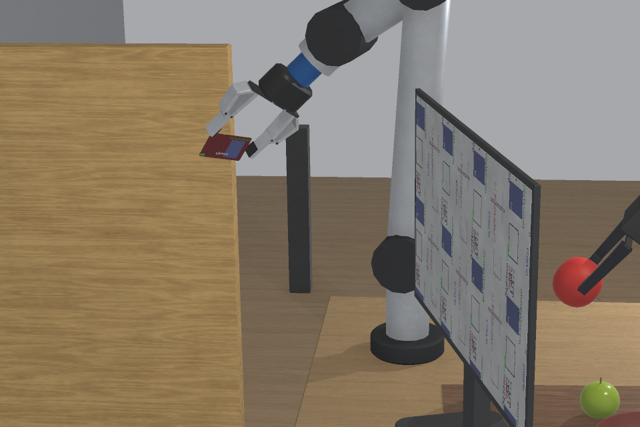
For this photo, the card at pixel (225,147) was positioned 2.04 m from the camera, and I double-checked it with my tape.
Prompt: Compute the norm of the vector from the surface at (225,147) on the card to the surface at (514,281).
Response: Approx. 0.68 m

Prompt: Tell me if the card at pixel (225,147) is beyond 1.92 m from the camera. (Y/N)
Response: Y

